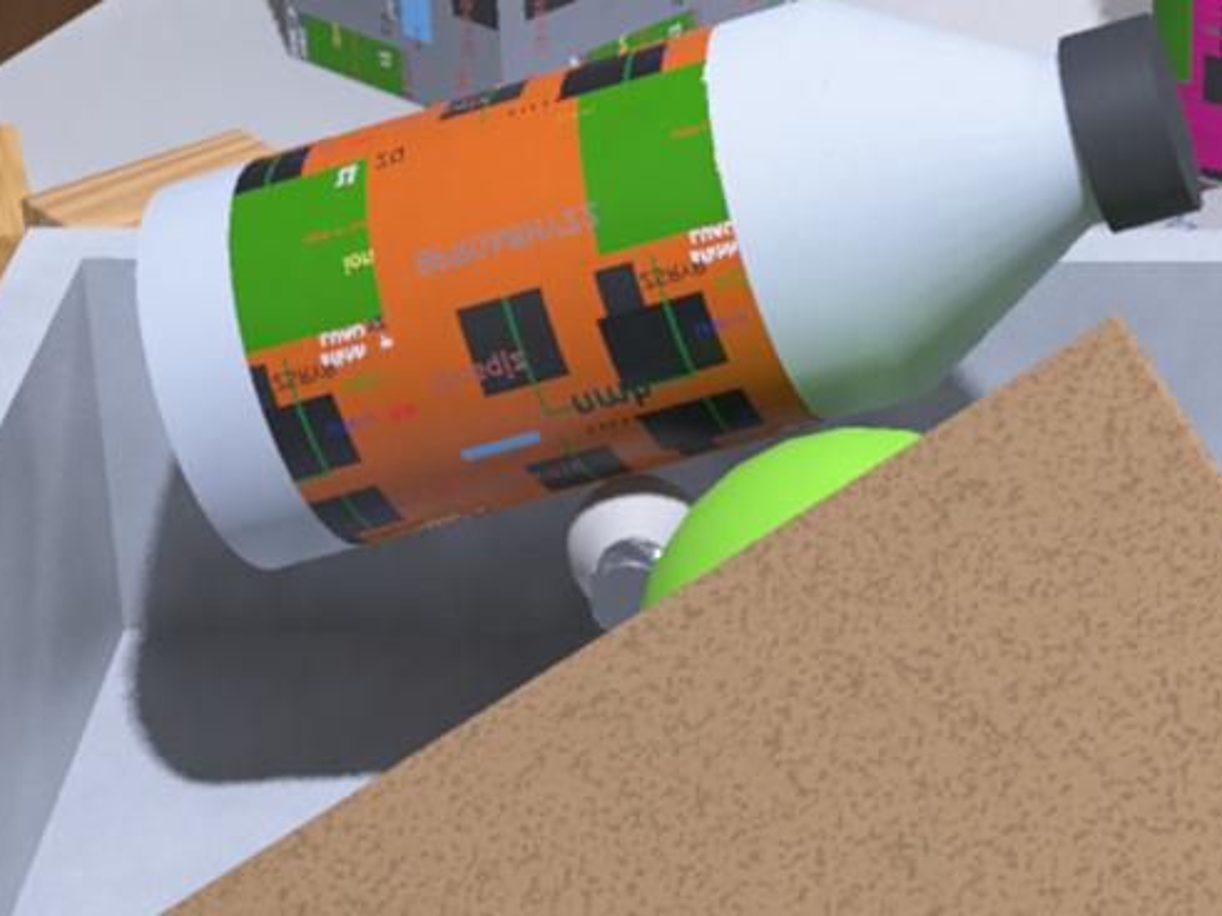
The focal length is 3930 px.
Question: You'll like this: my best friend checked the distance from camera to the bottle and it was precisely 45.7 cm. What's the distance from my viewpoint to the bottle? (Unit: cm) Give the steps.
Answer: Distance = 45.7 cm (your figure)
Answer: 45.7 cm
